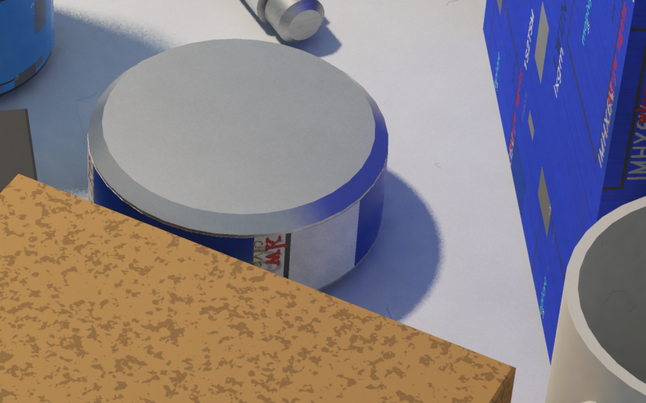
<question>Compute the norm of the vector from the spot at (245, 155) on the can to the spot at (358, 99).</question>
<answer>42 millimeters</answer>
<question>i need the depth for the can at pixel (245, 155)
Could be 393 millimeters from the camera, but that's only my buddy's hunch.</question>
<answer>676 millimeters</answer>
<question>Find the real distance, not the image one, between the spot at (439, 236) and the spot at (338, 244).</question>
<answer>44 millimeters</answer>
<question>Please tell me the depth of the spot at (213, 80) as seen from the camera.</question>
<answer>700 millimeters</answer>
